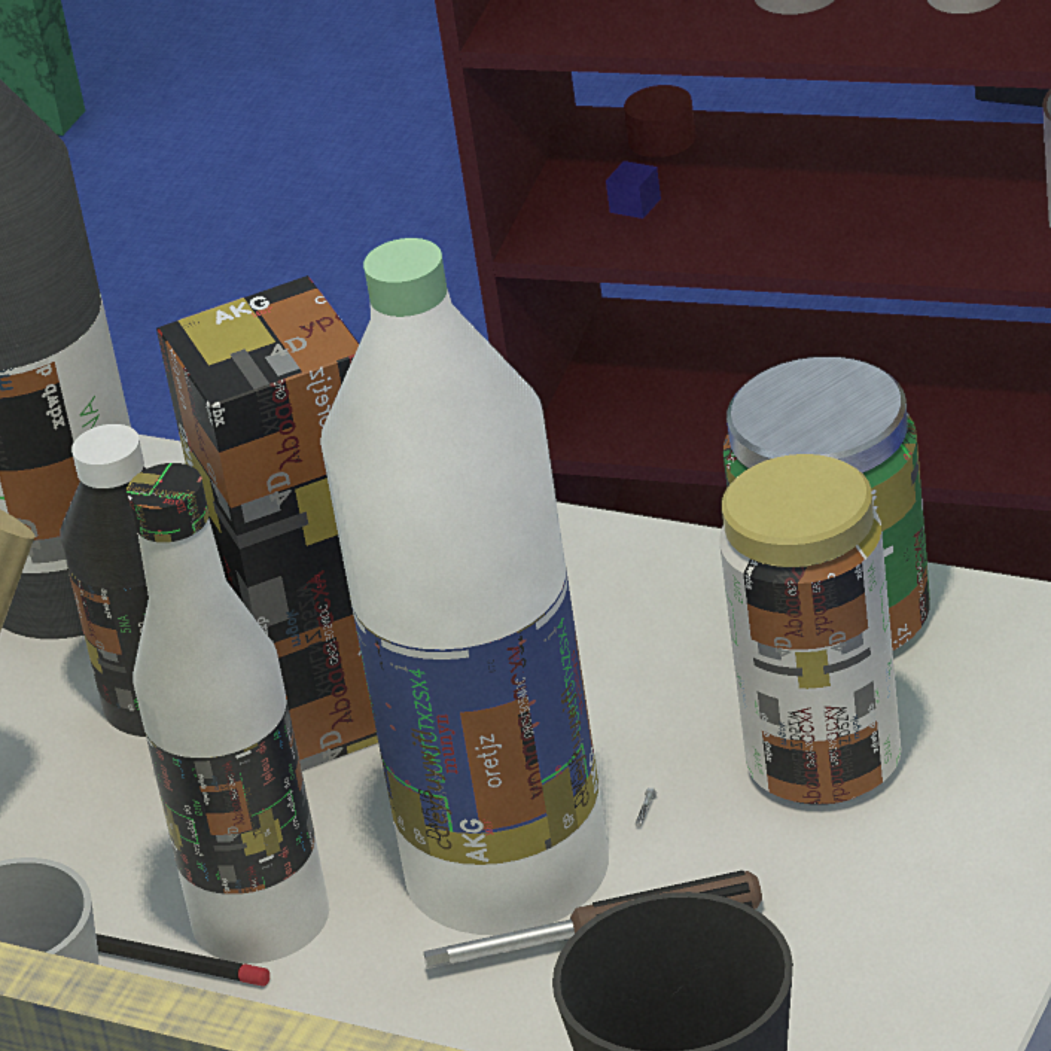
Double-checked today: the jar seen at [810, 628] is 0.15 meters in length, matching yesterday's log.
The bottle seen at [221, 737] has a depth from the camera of 1.62 meters.
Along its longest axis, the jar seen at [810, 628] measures 0.15 meters.
